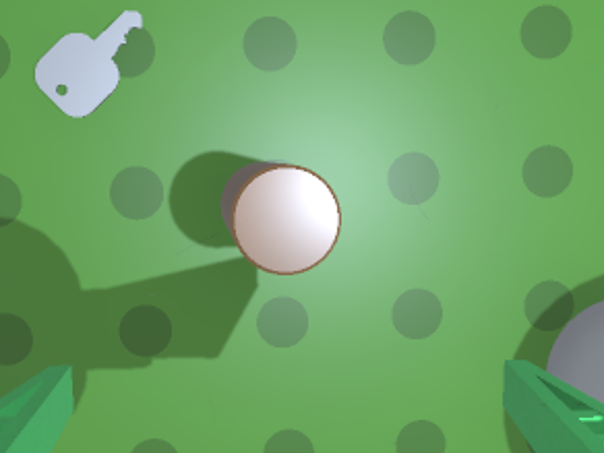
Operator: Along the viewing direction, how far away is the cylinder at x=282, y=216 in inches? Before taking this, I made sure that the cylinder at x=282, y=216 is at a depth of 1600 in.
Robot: That 1600 in doesn't fit this picture. I'd estimate 9.4 in.
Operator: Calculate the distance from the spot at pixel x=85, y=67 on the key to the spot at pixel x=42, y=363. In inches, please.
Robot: 4.3 in
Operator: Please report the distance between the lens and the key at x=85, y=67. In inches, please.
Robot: 11.9 in
